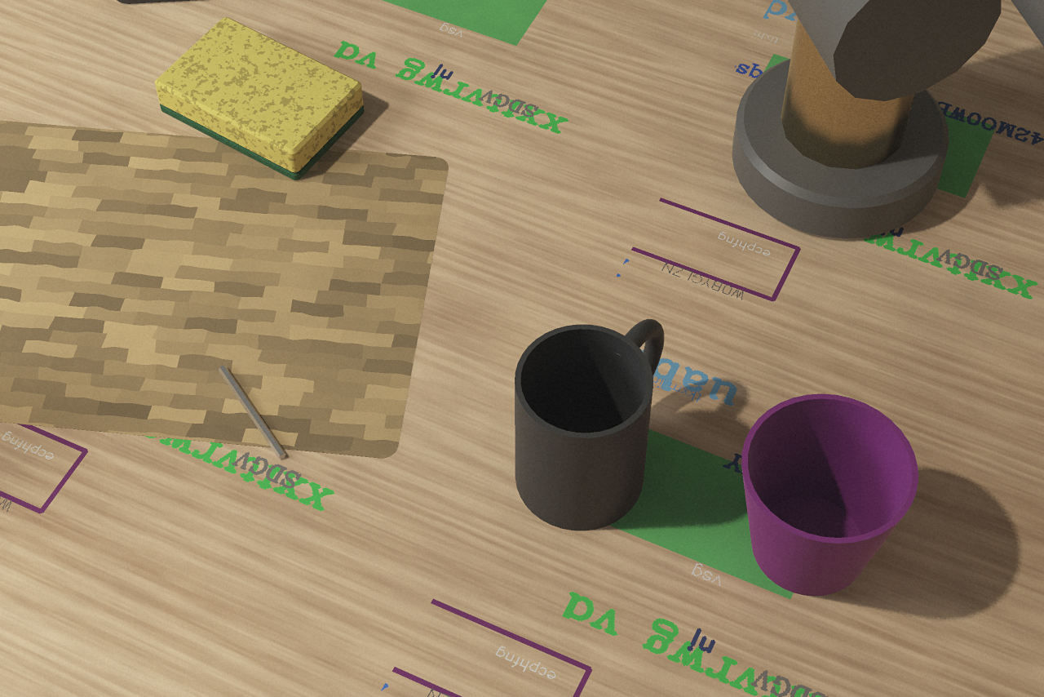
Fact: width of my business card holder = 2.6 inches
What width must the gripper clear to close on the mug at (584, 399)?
2.6 inches
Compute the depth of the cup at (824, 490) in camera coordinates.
36.6 inches
